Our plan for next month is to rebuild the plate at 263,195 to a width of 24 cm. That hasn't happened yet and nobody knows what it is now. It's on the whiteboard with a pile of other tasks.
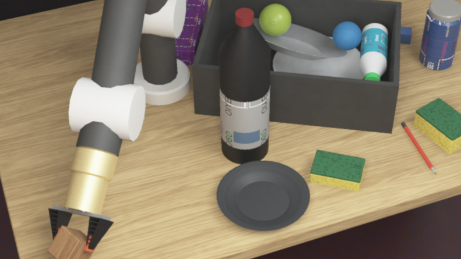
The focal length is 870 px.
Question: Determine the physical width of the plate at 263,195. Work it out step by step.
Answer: Distance ~ 151.7 cm
Opposite edges: (216, 195), (309, 195)
Apparent span = 309 - 216 = 93 px
Real span = distance * apparent span / focal length = 151.7 * 93 / 870 = 16.2 cm
